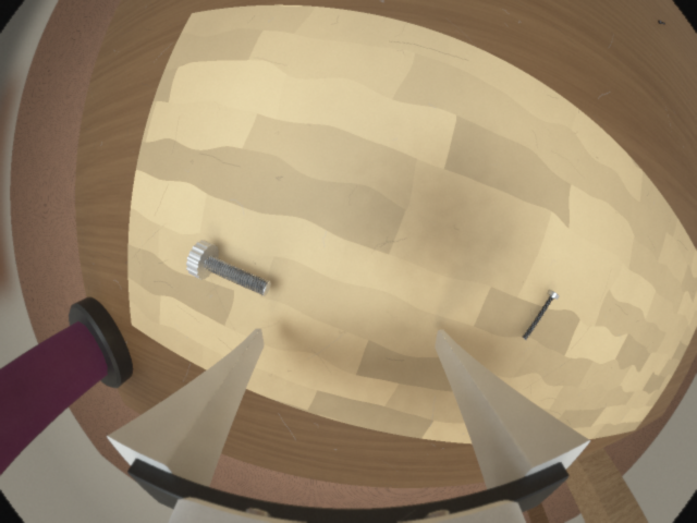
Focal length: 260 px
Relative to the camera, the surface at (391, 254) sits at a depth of 12 cm.
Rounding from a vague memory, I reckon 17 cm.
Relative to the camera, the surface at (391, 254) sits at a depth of 12 cm.
